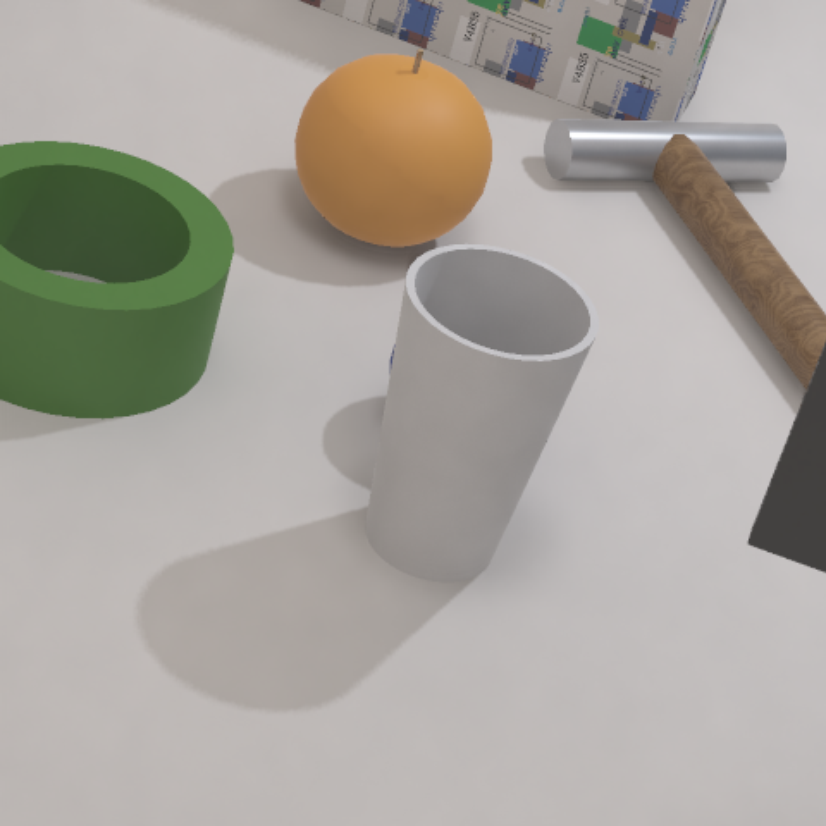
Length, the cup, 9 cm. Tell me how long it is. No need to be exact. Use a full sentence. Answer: The span of the cup along its longest direction is 9 cm.
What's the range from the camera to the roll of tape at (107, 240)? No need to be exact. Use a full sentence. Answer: The depth of the roll of tape at (107, 240) is 79 cm.
